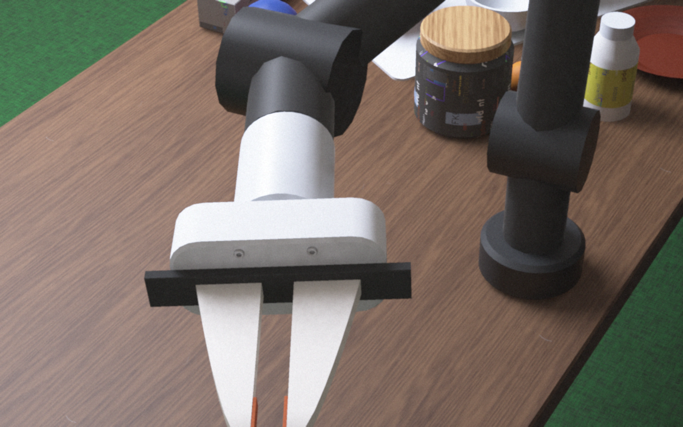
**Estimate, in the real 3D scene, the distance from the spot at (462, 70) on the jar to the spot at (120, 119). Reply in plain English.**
It's about 32.8 centimeters.

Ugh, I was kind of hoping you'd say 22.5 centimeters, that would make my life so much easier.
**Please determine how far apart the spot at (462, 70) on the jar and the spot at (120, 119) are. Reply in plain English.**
That's roughly 32.8 centimeters.

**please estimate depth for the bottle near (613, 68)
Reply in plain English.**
About 112.9 centimeters from the camera.

